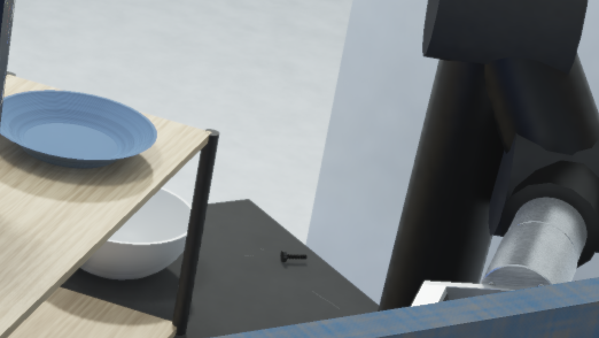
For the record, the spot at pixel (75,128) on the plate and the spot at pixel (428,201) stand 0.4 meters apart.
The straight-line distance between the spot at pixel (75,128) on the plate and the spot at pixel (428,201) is 0.4 meters.
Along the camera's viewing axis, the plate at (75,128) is 1.9 meters out.
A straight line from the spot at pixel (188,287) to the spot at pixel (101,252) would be 0.1 meters long.
